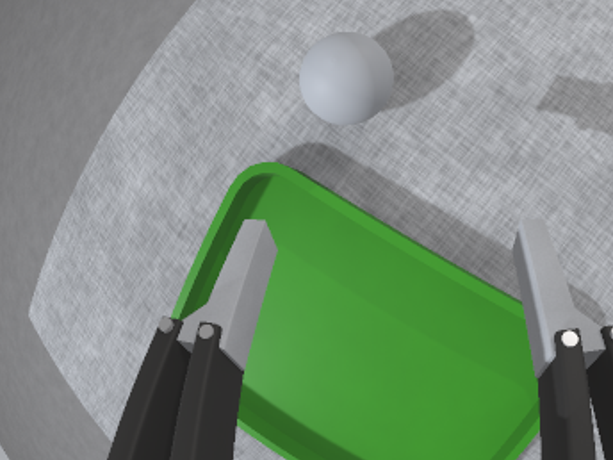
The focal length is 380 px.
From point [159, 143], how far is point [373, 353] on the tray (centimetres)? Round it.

23 centimeters.

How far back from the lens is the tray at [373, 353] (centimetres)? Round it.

24 centimeters.

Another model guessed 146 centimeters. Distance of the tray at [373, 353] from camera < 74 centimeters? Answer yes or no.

Yes.

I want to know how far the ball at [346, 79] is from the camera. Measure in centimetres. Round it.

19 centimeters.

